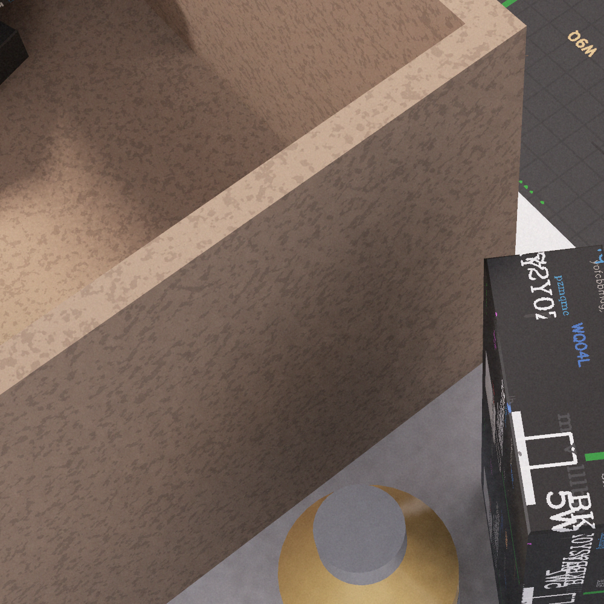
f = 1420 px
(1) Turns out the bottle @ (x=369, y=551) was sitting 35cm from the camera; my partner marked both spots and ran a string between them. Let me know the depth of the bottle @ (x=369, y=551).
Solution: 35cm
